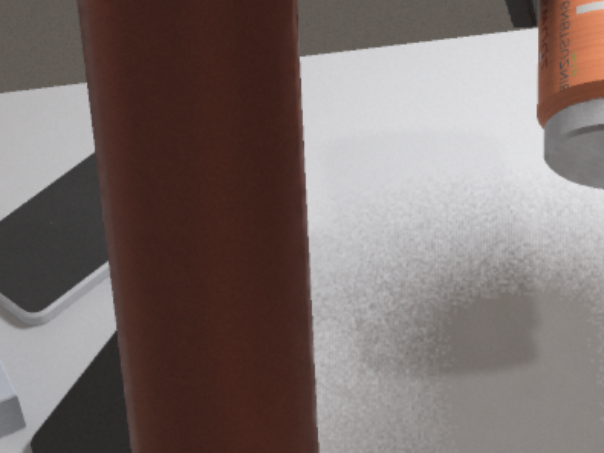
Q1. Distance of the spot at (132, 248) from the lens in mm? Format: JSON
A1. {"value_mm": 719}

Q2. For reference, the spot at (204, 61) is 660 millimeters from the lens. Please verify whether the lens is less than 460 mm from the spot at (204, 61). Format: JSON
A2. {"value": false}

